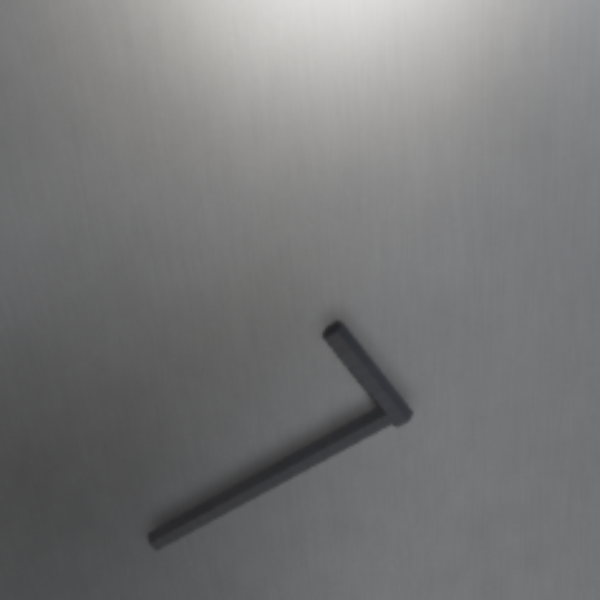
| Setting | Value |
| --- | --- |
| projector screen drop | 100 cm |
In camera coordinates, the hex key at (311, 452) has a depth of 21.9 cm.
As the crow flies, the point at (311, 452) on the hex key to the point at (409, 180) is 5.8 cm.
